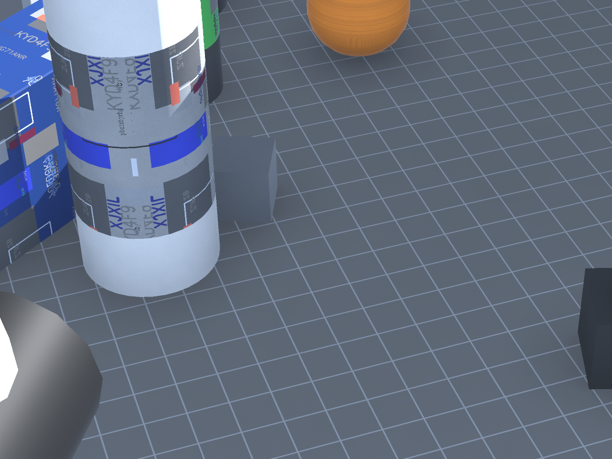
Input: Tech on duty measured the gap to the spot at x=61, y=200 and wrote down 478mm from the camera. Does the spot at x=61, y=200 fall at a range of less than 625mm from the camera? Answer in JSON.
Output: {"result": true}
